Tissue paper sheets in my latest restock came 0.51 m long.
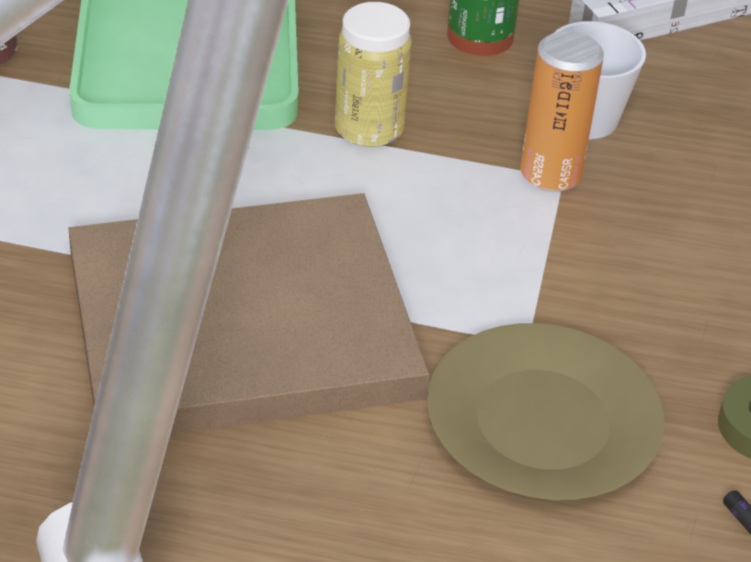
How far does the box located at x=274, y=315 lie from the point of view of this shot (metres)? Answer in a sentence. The box located at x=274, y=315 has a depth from the camera of 1.24 m.
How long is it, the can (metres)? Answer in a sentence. The longest visible dimension of the can is 0.14 m.
